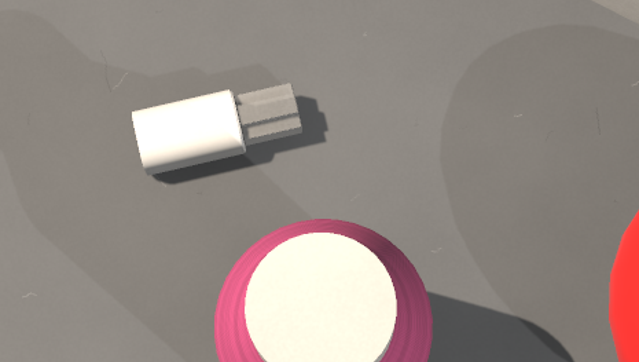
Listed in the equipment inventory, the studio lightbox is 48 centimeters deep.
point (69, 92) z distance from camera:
45.8 centimeters.
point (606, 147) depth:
45.2 centimeters.
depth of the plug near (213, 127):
44.1 centimeters.
